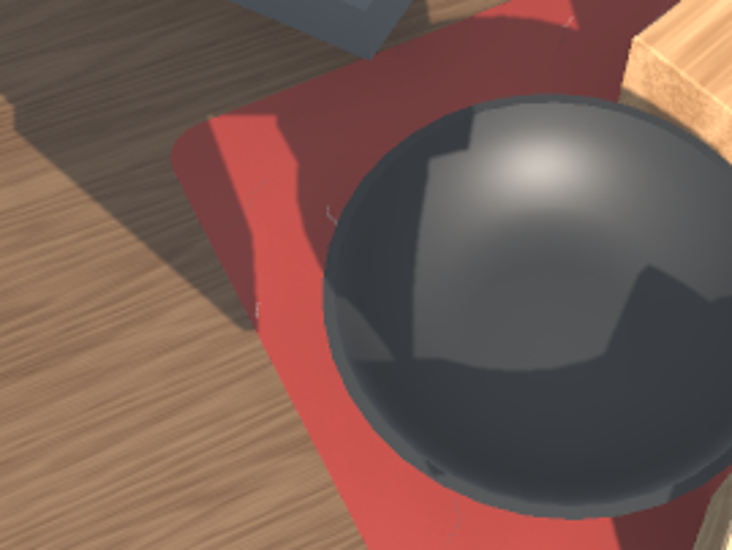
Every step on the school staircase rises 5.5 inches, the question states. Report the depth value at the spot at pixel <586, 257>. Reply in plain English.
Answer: About 11.3 inches.
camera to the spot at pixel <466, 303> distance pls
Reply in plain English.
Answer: Close to 11.1 inches.
